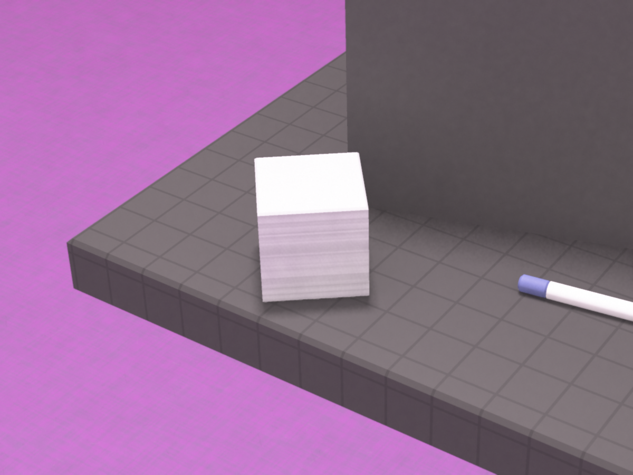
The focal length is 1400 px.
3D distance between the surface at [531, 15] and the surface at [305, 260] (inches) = 5.4
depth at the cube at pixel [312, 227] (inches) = 22.6
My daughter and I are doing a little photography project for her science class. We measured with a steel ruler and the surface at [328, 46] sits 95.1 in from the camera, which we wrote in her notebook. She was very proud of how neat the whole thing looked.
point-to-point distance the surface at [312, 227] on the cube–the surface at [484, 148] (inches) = 3.7
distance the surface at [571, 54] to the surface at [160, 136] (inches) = 64.4
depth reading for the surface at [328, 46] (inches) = 95.1
